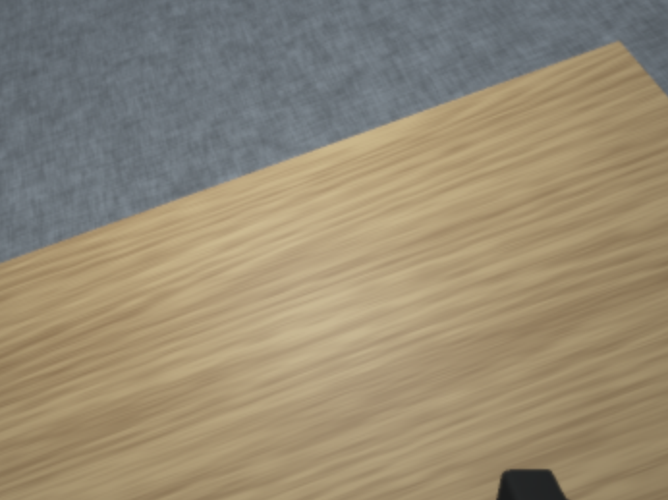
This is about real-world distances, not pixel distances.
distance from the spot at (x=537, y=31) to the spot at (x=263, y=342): 52 inches.
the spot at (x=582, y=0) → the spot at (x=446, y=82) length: 15 inches.
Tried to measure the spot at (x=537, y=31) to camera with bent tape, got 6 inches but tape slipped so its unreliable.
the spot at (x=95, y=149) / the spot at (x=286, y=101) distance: 18 inches.
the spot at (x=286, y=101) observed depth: 59 inches.
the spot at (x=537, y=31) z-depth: 59 inches.
